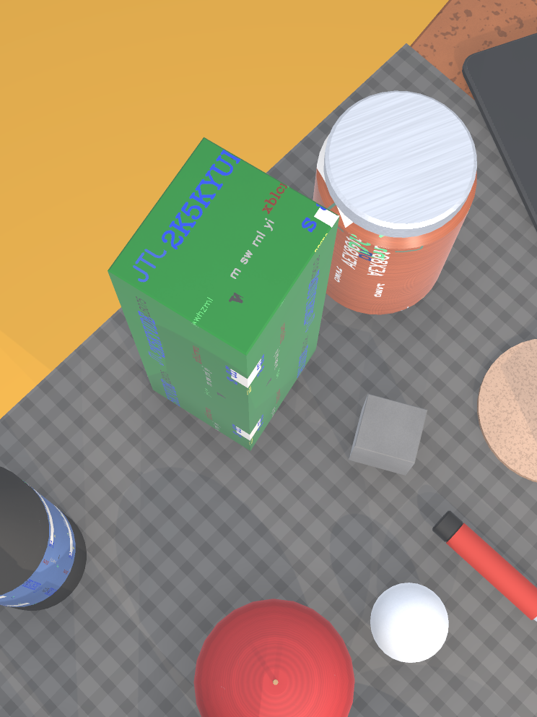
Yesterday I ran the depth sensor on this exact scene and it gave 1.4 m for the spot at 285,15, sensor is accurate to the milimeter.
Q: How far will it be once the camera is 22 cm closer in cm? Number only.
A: 118
